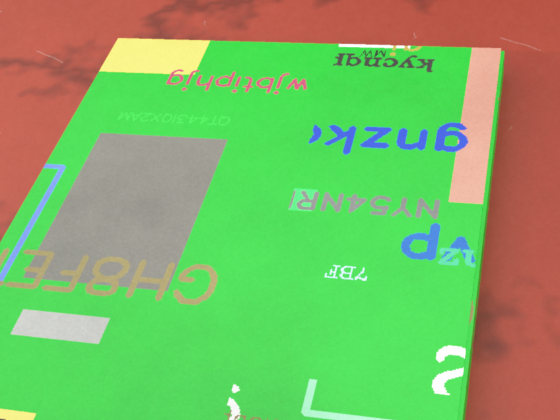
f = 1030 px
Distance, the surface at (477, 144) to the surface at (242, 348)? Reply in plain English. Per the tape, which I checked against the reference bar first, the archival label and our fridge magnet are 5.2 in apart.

3.7 in or so.

